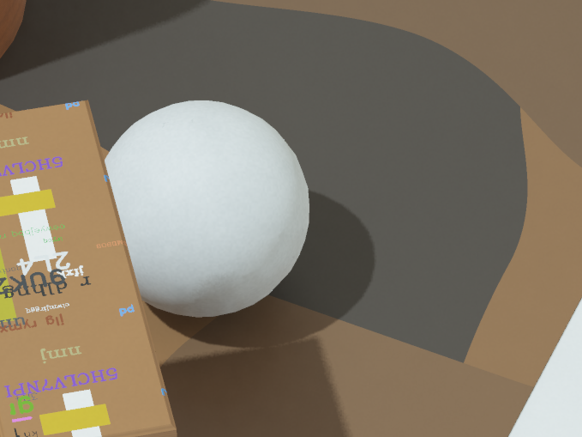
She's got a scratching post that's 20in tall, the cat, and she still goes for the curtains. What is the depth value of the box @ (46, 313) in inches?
About 26in
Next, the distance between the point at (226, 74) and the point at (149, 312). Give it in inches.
About 3in
